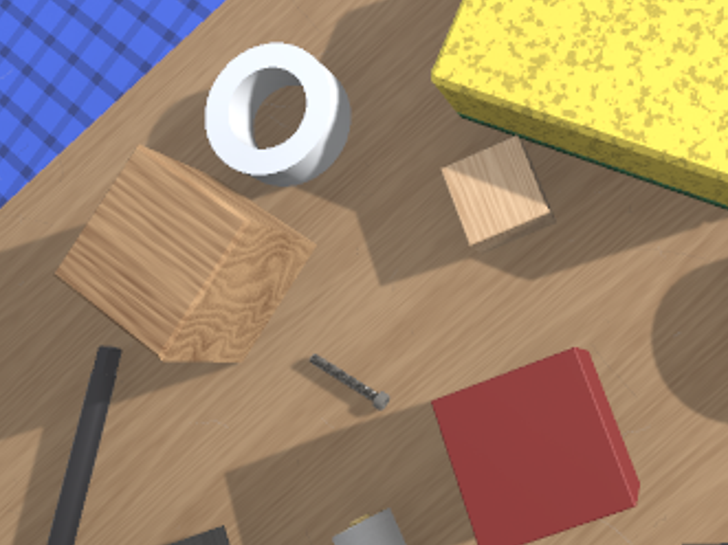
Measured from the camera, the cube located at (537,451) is 9in away.
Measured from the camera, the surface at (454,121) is 11in away.
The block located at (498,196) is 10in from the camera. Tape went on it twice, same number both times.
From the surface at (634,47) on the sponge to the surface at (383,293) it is 5in.
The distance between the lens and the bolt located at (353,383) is 11in.
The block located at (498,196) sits 10in from the camera.
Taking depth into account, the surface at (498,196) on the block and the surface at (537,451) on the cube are 3in apart.
